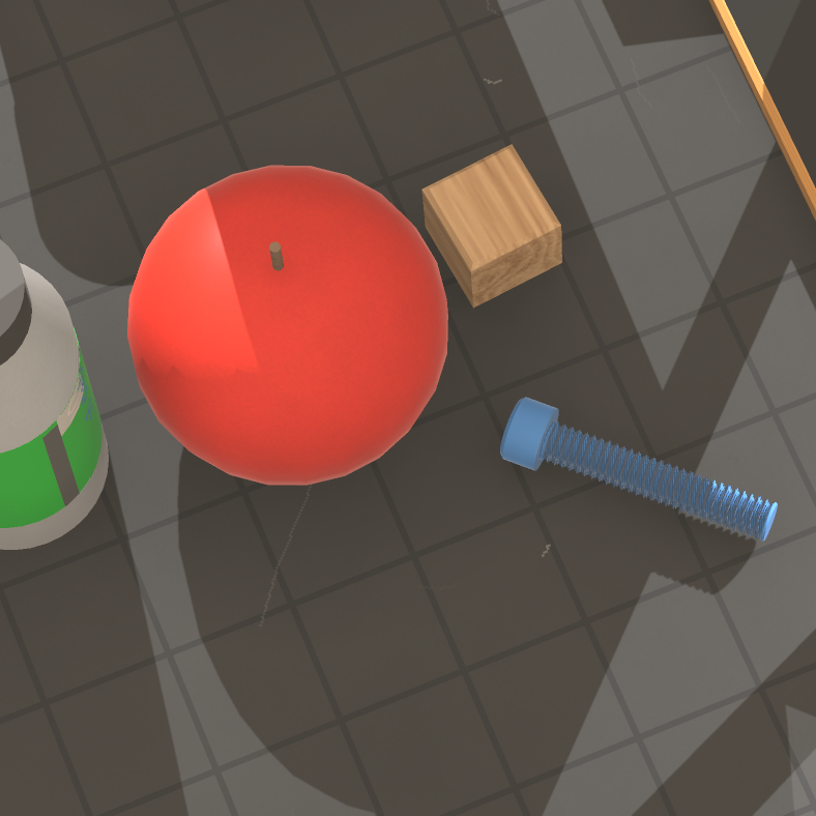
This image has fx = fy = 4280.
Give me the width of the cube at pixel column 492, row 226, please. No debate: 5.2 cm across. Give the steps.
Physical span = 5.2 cm (as stated)
So the width is 5.2 cm.
